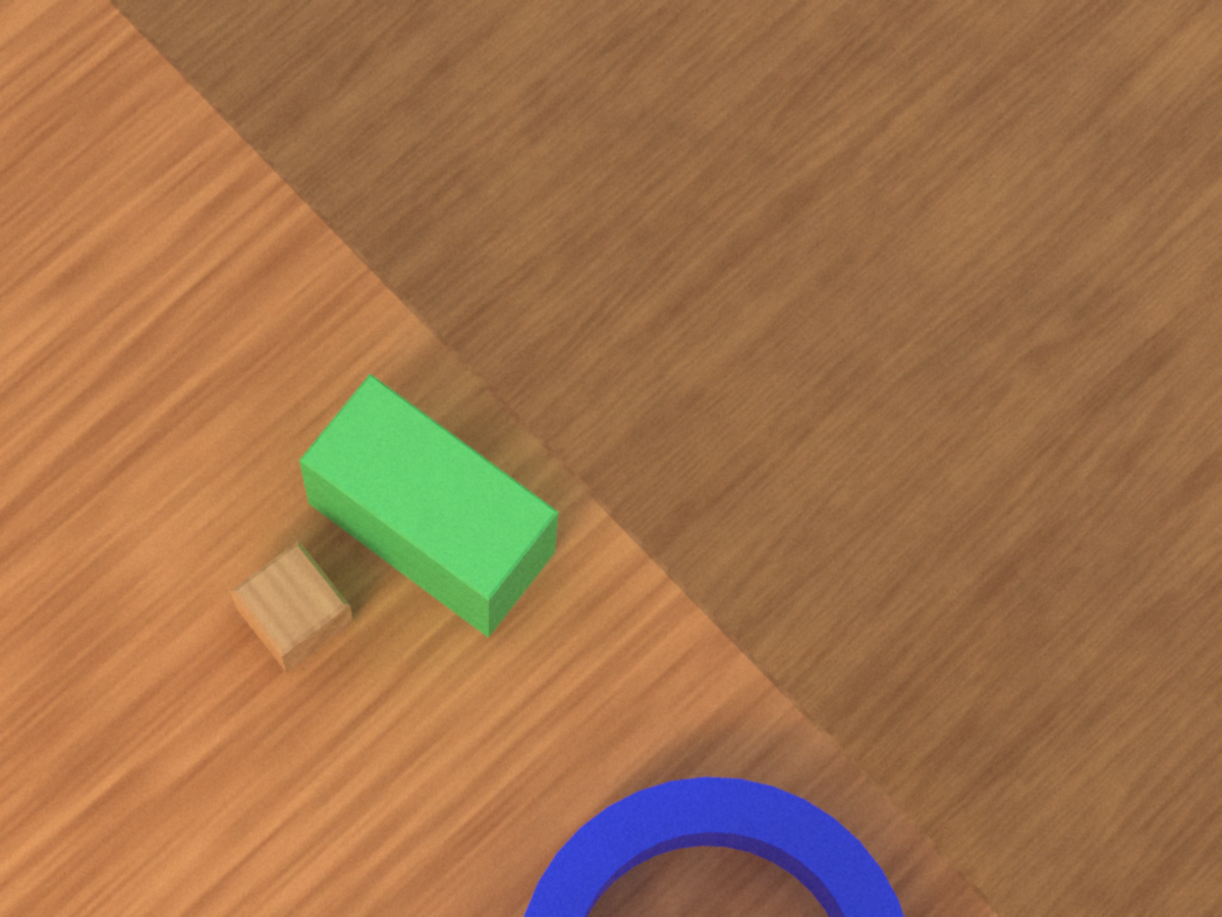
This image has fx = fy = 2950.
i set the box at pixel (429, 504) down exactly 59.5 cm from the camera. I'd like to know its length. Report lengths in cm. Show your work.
Depth = 59.5 cm (as stated)
Edge pixels: (325, 427), (531, 581)
Span in pixels = sqrt((531 - 325)^2 + (581 - 427)^2) = 257 px
True span = depth * span in pixels / focal length = 59.5 * 257 / 2950 = 5.2 cm
